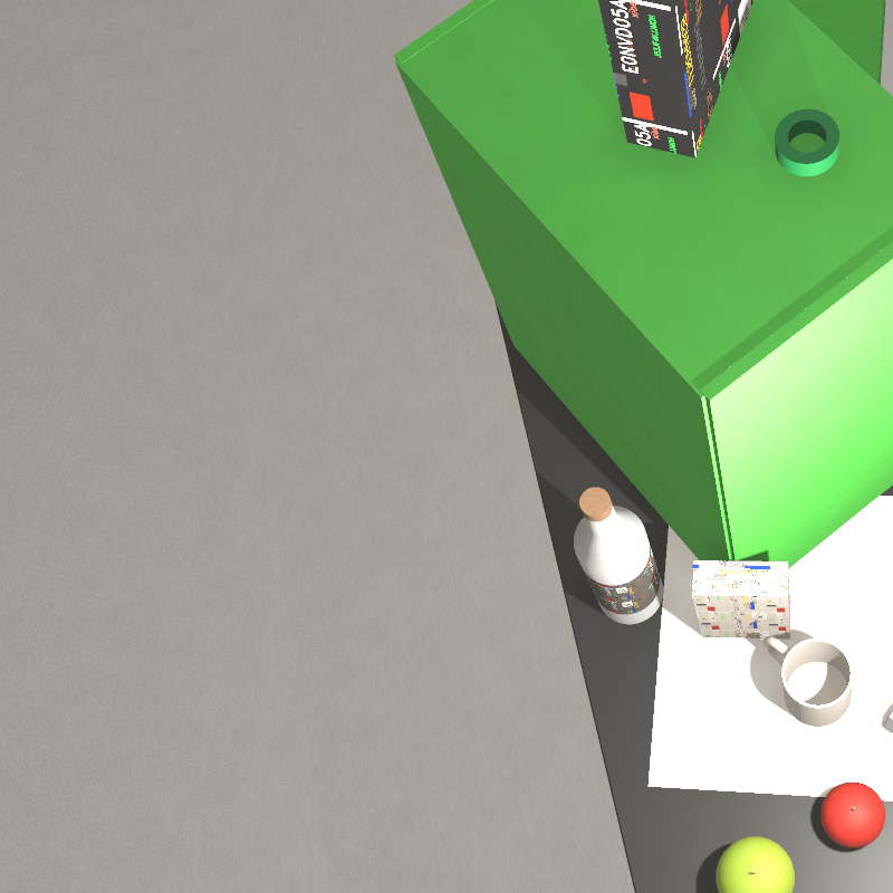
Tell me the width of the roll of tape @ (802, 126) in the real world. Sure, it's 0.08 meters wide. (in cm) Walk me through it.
Physical span = 8.0 cm (your figure)
There's nothing to calculate: the width is 8.0 cm.
